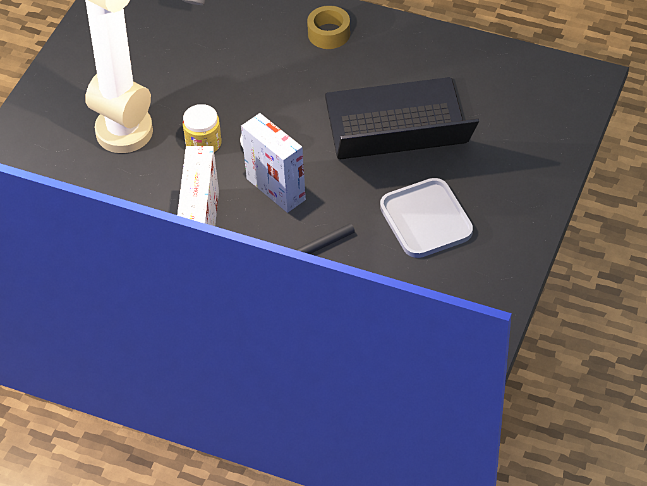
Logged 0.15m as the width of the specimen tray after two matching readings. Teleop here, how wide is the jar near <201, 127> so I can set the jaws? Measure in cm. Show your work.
Distance ≈ 402.9 cm
Edge pixels: (184, 130), (219, 126)
Size in pixels = √((219 - 184)² + (130 - 126)²) = 35 px
Focal length ≈ 1670 px
Real size = distance · size in pixels / focal length = 402.9 · 35 / 1670 = 8.4 cm
